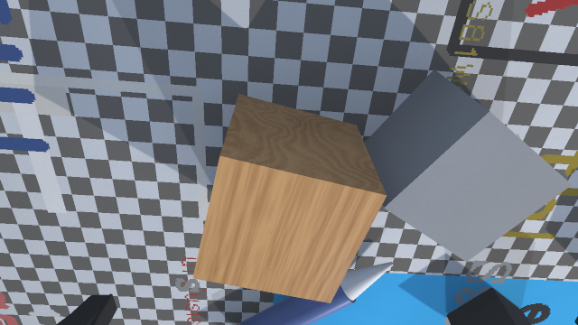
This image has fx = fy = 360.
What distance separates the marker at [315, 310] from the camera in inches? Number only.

6.3

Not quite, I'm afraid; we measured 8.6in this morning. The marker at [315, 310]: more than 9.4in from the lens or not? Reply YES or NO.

NO

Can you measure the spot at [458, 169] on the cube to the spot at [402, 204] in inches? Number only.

1

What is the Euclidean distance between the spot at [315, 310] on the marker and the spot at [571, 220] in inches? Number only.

6.4

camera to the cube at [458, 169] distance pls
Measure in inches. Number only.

5.2

